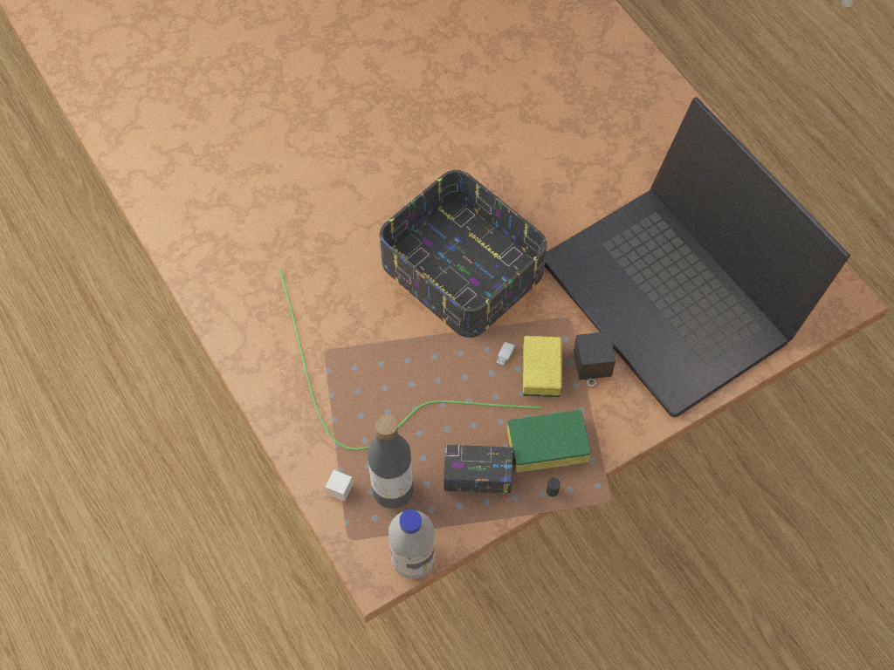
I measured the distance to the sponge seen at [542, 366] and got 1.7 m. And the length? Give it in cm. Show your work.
Distance from the camera ≈ 170.0 cm, as given
Opposite edges: (542, 337), (542, 396)
Apparent span = 396 − 337 = 59 px
Focal length ≈ 1330 px
True span = distance from the camera × apparent span / focal length = 170.0 × 59 / 1330 = 7.5 cm
